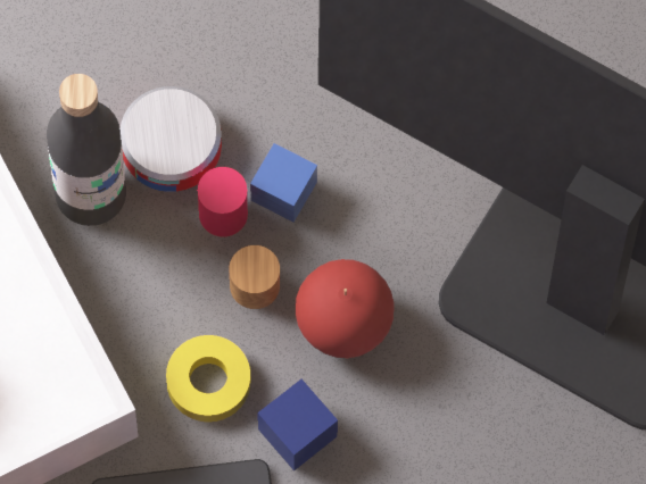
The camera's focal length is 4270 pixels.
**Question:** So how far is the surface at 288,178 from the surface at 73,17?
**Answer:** 0.25 m

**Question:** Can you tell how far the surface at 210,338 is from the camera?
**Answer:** 3.52 m

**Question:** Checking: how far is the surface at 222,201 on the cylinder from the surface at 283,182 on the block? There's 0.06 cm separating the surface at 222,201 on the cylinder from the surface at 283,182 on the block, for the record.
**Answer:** I think there's been a mix-up: it looks like 0.06 m, not 0.06 cm.

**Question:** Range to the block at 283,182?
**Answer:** 3.55 m

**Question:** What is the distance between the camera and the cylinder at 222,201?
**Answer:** 3.52 m

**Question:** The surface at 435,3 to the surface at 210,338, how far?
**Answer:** 0.46 m

